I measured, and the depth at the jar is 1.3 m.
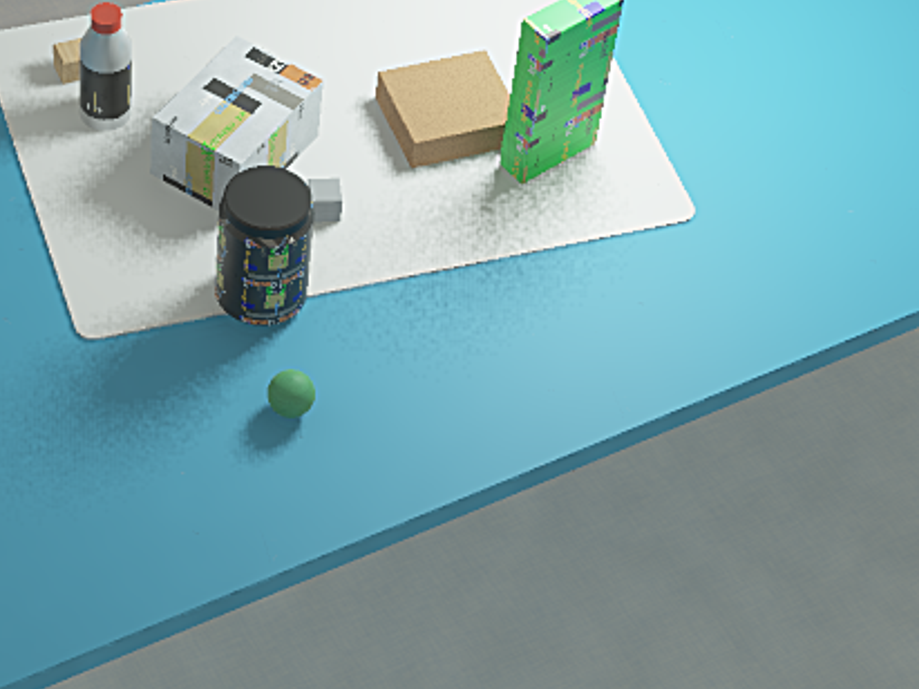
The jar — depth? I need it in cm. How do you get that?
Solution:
Distance from the camera = 130.0 cm, as given
Answer: 130.0 cm
